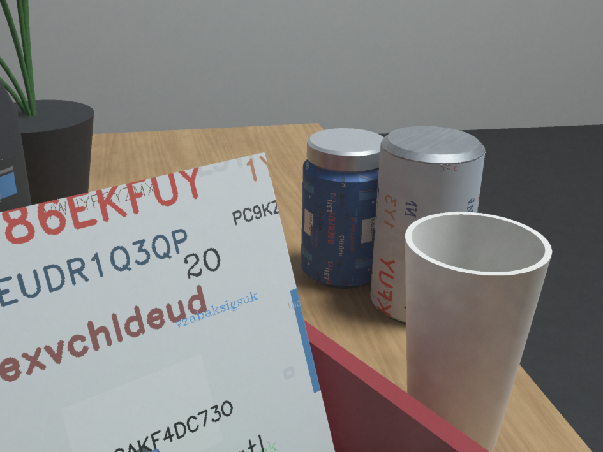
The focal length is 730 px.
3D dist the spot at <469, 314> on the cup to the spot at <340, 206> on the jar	18.7 cm
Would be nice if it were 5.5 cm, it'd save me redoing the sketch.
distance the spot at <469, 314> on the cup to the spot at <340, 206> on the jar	18.7 cm
